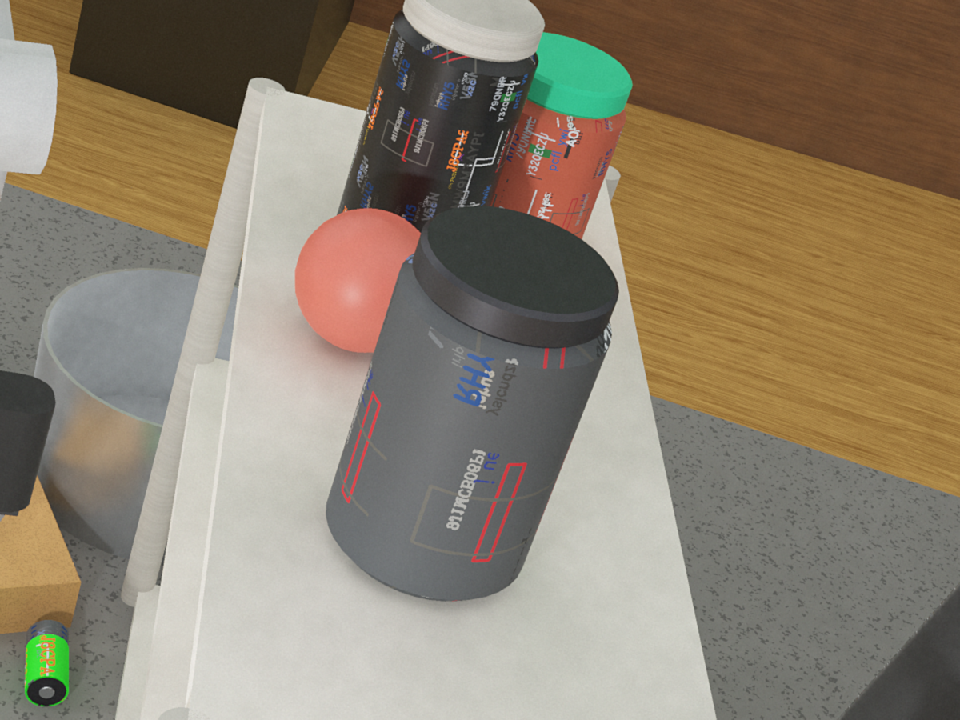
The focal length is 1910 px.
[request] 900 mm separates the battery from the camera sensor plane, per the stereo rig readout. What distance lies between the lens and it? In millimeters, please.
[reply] 900
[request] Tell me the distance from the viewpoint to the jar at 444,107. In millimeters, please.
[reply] 676
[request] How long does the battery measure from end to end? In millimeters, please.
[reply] 43
